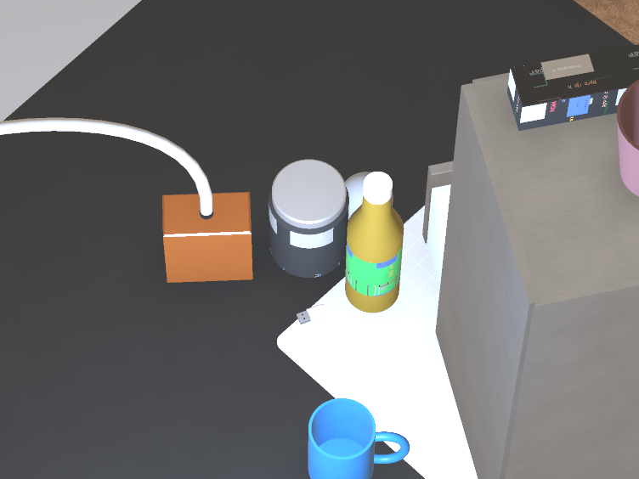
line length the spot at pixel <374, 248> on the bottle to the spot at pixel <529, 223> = 0.4 m
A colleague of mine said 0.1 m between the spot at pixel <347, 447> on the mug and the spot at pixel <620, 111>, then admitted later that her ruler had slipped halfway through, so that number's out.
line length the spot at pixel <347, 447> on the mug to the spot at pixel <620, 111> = 0.6 m
